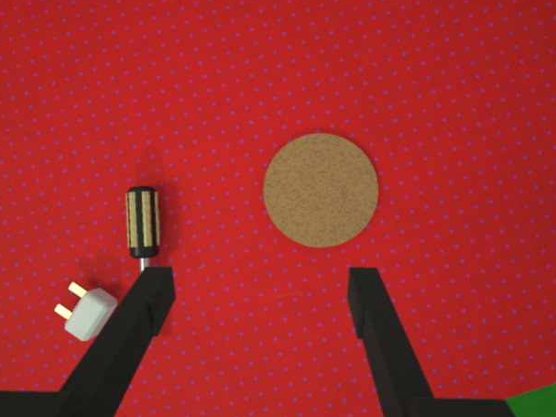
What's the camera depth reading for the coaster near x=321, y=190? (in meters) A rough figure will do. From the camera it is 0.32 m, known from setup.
0.32 m
